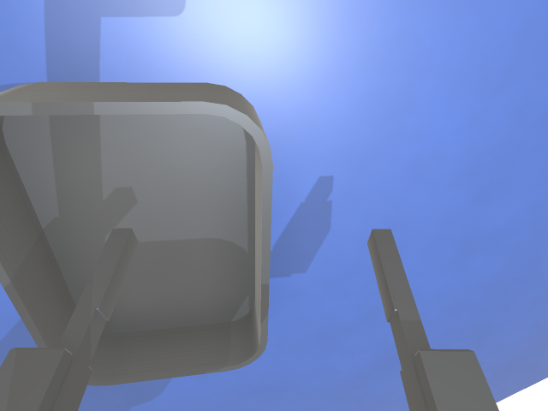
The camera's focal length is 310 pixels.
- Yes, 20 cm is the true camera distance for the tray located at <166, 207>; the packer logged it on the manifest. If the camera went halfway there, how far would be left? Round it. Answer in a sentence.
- Going by the figure you gave, it's 10 cm.
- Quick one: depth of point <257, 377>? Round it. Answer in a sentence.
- The camera is 32 cm from point <257, 377>.
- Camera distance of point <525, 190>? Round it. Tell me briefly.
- 24 cm from the camera.
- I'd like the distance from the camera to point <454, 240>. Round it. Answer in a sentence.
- The camera is 26 cm from point <454, 240>.
